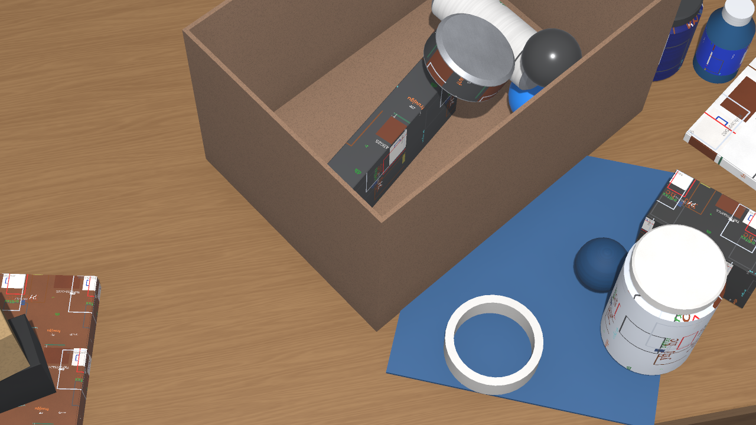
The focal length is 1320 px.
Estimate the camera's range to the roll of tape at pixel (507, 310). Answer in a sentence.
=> It's about 1.26 m away.
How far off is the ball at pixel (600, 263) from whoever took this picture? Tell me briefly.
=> Somewhere near 1.24 m.
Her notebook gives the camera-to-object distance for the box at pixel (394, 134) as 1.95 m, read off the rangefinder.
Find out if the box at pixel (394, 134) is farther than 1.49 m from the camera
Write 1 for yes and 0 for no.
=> 1
